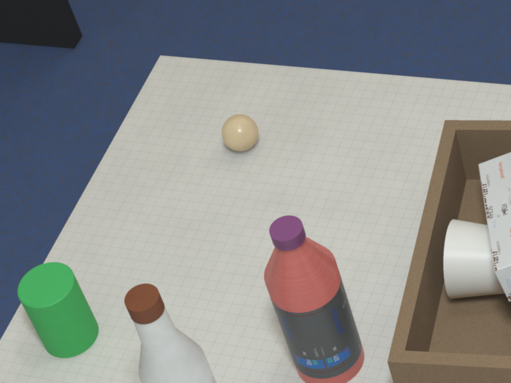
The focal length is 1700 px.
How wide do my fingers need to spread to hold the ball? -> 0.04 metres.
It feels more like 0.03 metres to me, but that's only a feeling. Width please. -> 0.04 metres.
